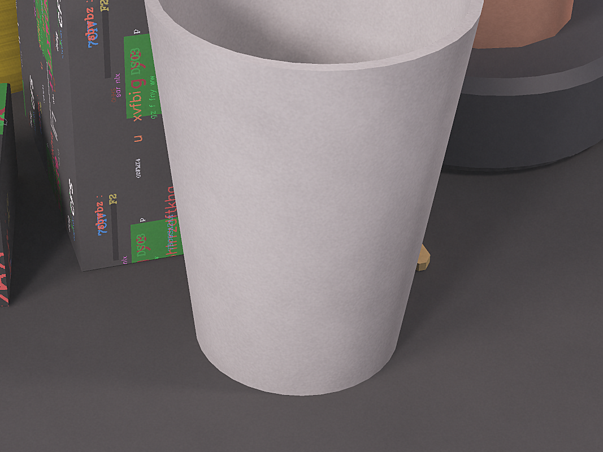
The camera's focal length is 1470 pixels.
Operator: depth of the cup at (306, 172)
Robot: 33.7 centimetres.
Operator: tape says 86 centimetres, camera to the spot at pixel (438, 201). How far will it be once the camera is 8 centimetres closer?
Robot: 78 centimetres.
